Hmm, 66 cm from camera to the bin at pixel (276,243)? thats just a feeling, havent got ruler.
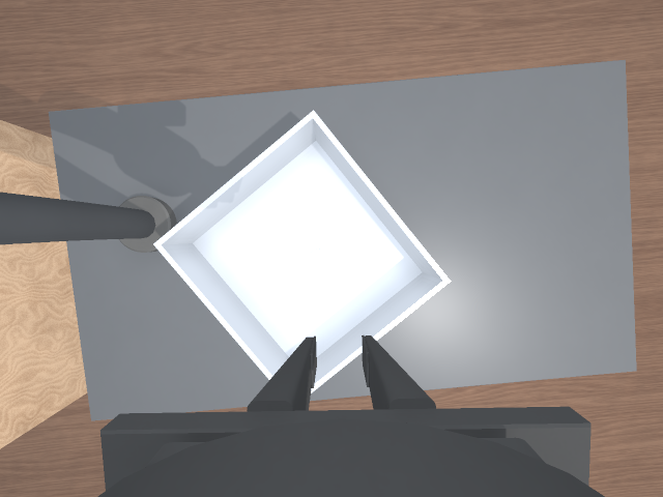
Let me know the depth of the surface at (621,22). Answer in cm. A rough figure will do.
101
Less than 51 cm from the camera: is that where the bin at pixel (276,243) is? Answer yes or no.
yes
